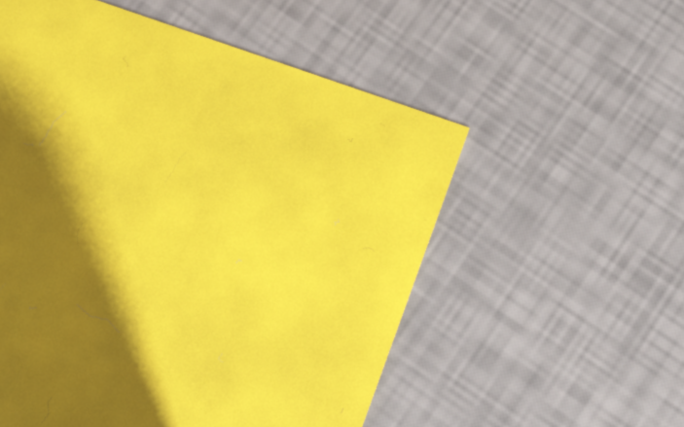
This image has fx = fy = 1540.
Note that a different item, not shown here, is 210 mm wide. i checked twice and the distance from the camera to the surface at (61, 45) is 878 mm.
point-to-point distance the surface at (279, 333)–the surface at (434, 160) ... 130 mm.
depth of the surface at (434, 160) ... 859 mm.
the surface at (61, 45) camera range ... 878 mm.
